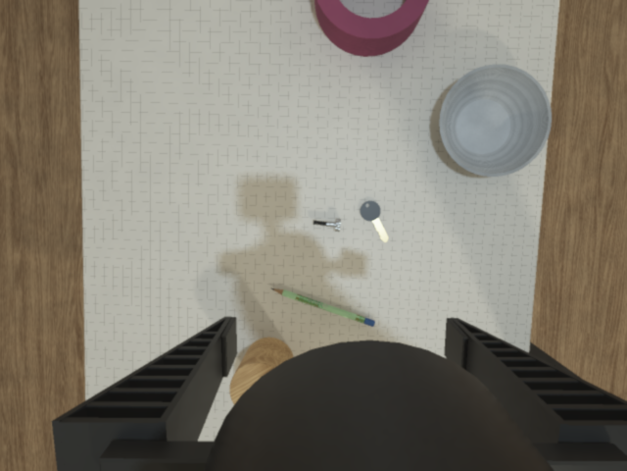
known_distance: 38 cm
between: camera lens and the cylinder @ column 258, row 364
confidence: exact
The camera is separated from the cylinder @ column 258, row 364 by 38 cm.
